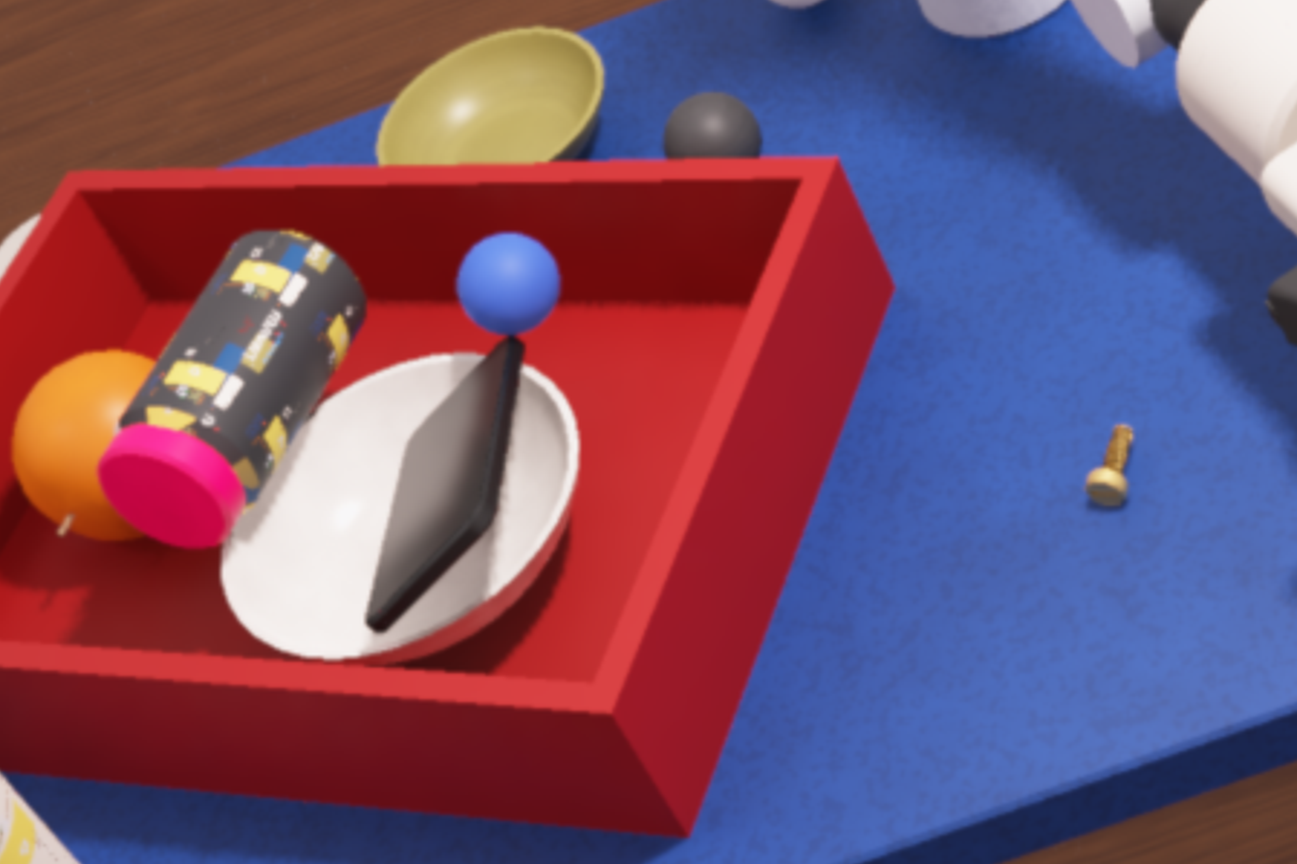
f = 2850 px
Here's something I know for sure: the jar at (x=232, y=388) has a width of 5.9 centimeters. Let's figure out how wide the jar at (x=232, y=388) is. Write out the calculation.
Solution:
Actual span ~ 5.9 cm (from the question)
So the width is 5.9 cm.
